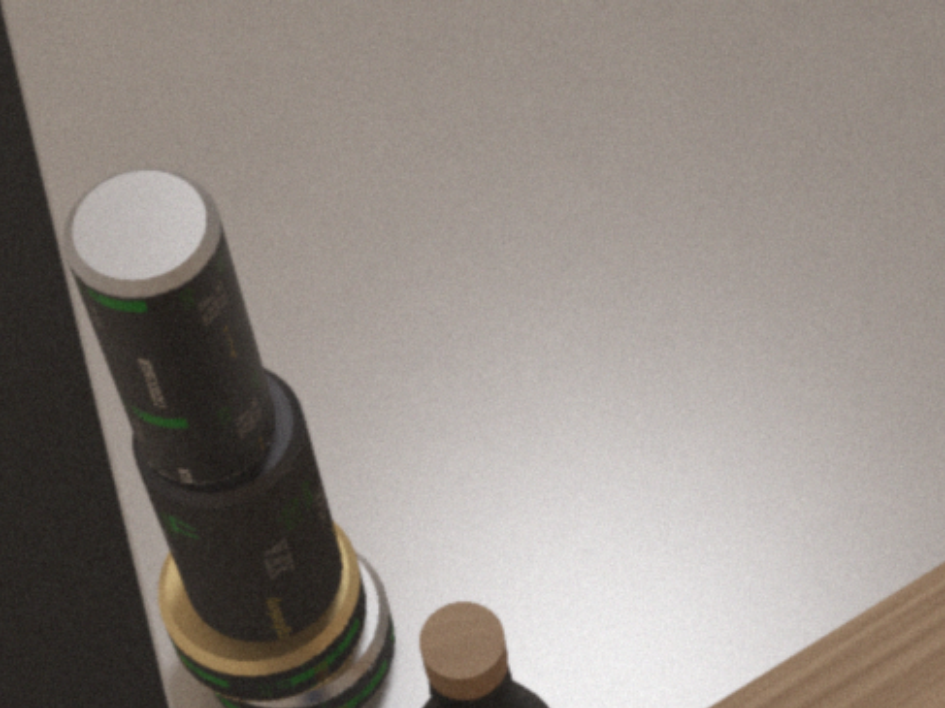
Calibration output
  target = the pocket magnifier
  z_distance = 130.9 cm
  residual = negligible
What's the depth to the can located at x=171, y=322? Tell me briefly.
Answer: The can located at x=171, y=322 sits 90.4 cm from the camera.
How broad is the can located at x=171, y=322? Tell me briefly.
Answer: Edge to edge, the can located at x=171, y=322 spans 5.1 cm.
